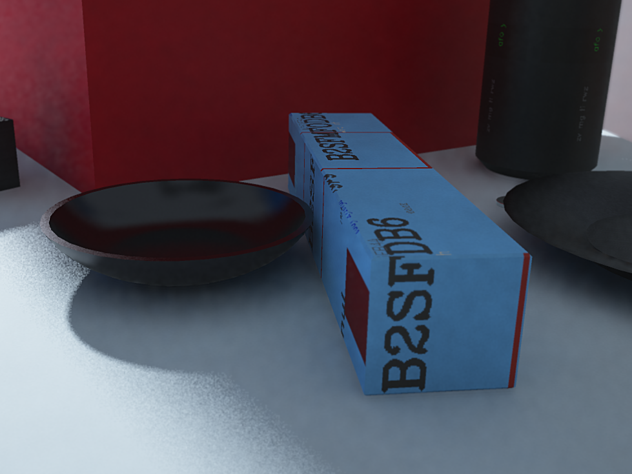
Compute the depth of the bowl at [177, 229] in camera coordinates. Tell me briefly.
The camera sees the bowl at [177, 229] at a depth of 30.8 cm.
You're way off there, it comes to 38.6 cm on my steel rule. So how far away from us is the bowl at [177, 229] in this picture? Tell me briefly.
The distance between the lens and the bowl at [177, 229] is 38.6 cm.
